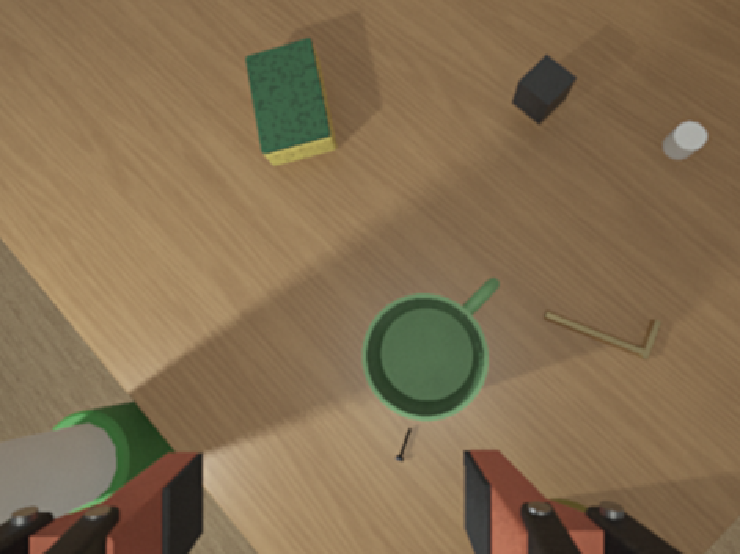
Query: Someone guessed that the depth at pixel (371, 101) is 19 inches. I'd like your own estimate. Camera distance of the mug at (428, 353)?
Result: 14.6 inches
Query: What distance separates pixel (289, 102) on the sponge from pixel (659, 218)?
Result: 13.3 inches
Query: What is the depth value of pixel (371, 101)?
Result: 16.6 inches
